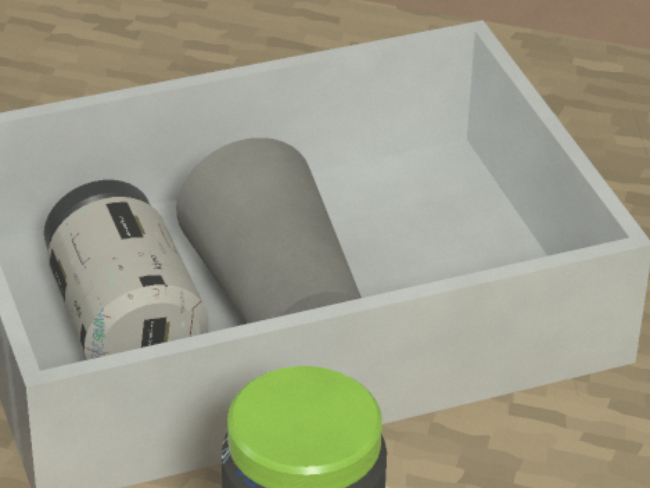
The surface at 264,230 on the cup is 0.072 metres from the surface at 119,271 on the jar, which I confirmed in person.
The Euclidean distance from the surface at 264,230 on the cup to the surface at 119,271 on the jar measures 0.072 metres.
